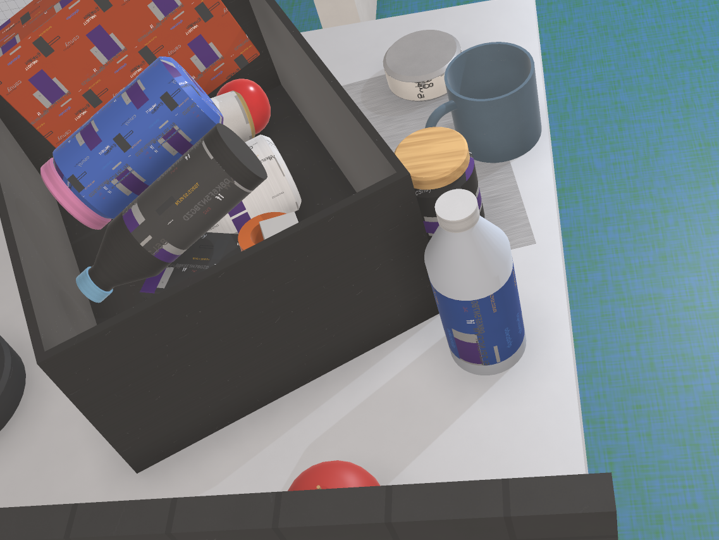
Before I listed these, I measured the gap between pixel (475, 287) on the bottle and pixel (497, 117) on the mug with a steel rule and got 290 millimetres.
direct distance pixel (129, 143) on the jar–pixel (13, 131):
292 millimetres.
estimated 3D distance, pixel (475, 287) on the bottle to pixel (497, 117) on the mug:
290 millimetres.
